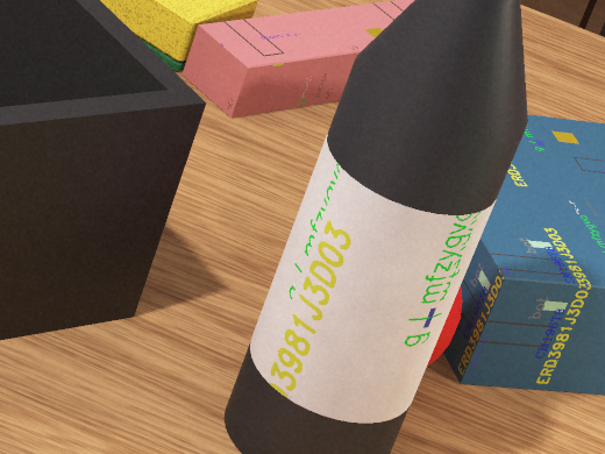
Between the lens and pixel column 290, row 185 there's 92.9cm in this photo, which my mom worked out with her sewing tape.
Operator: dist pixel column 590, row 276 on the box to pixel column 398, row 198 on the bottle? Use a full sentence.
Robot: The direct distance between pixel column 590, row 276 on the box and pixel column 398, row 198 on the bottle works out to 15cm.
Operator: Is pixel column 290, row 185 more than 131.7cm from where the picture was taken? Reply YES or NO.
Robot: NO
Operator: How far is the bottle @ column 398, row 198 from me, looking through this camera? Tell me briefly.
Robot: The depth at the bottle @ column 398, row 198 is 71.6cm.
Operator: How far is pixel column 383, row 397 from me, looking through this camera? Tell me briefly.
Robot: The camera is separated from pixel column 383, row 397 by 75.7cm.
